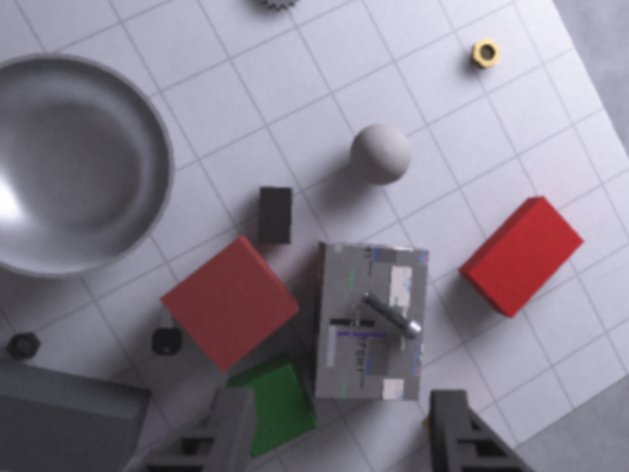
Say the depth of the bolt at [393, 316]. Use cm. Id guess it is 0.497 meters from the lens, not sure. Depth: 38.4 cm.
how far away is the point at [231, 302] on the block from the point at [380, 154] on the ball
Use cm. My estimate is 13.3 cm.
